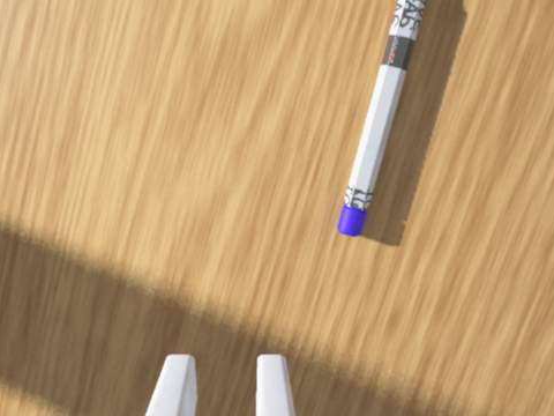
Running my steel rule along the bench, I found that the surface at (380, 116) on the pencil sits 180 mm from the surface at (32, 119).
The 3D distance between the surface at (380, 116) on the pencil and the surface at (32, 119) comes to 180 mm.
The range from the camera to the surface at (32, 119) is 294 mm.
